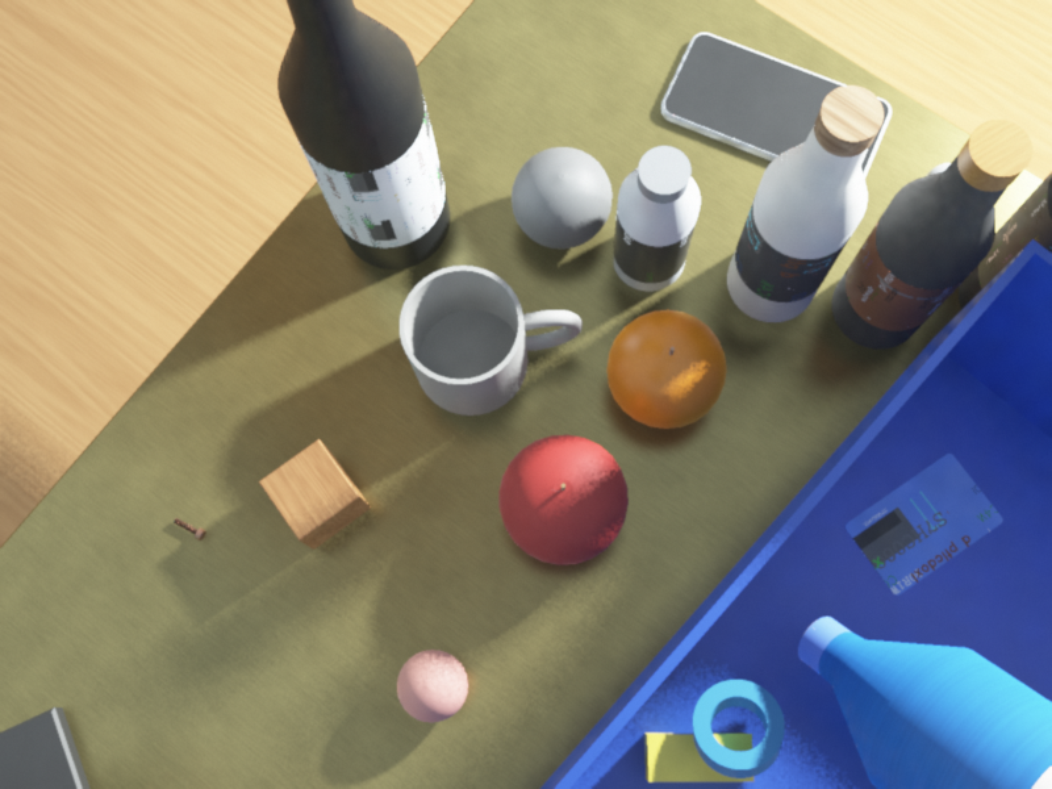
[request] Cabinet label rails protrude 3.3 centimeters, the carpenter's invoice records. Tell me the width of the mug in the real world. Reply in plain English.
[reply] Something like 8.9 centimeters.
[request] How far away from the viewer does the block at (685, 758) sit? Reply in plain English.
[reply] Looks like 68.1 centimeters.
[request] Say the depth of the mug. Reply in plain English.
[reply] 78.1 centimeters or so.
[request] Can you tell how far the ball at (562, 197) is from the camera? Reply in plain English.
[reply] The ball at (562, 197) sits about 74 centimeters away.
